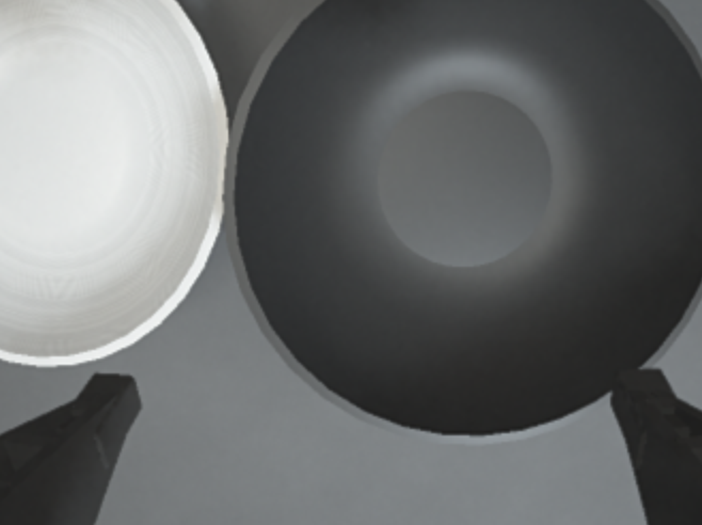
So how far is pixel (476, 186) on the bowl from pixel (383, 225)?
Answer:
3.3 centimetres
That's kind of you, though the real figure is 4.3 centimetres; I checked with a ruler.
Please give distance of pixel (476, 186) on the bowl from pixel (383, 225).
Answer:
4.3 centimetres
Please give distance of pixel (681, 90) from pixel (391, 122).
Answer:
11.8 centimetres
